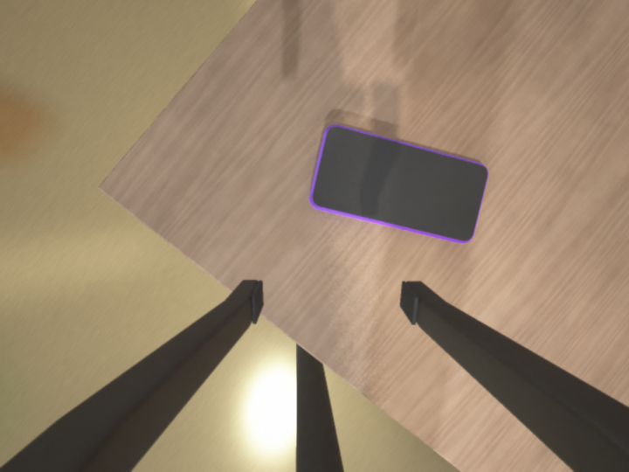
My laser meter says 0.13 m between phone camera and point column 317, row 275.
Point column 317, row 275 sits 0.13 m from the camera.
